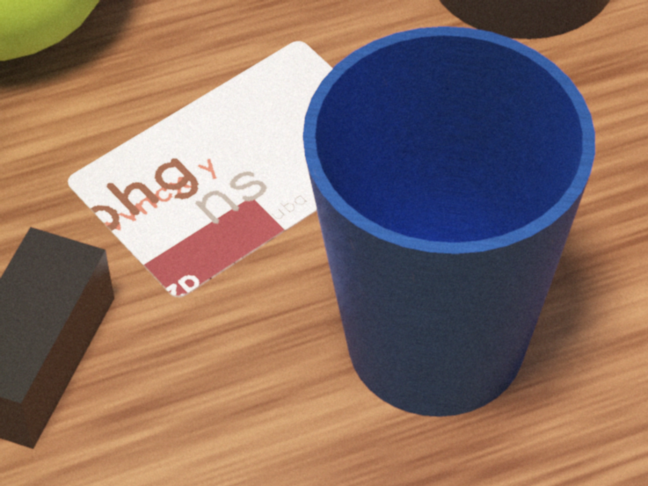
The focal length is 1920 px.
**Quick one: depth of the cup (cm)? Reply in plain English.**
50.3 cm.

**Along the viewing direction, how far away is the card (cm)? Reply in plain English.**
The camera is 55.1 cm from the card.

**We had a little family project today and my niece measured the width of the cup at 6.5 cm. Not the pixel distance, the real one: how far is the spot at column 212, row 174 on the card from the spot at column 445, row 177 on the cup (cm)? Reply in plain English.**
It comes to 8.2 cm.

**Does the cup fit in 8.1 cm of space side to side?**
Yep.

